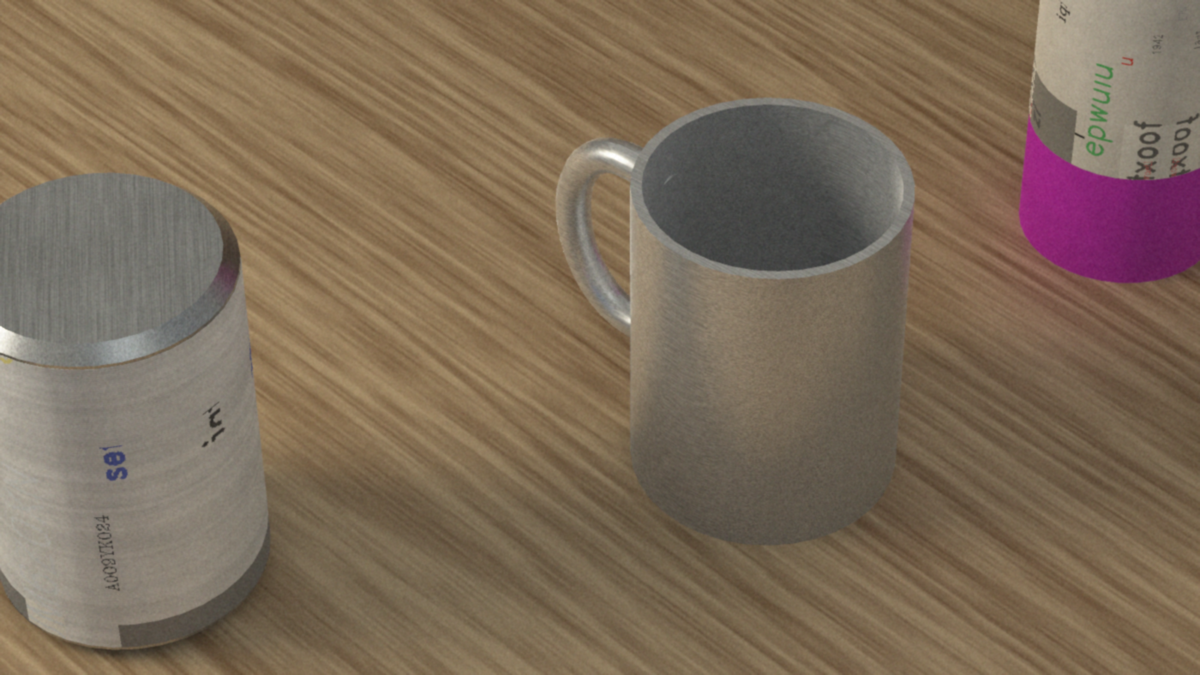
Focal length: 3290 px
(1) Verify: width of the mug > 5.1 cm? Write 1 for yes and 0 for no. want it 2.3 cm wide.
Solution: 1
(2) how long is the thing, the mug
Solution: 12.2 cm
